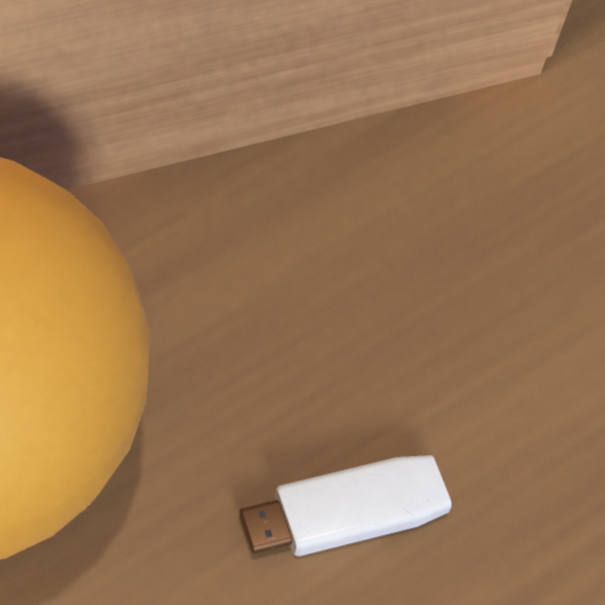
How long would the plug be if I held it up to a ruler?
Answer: 3.5 cm
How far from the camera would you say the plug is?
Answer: 29.6 cm
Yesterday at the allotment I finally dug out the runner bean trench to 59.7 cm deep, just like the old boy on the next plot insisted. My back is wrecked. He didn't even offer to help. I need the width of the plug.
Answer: 1.2 cm
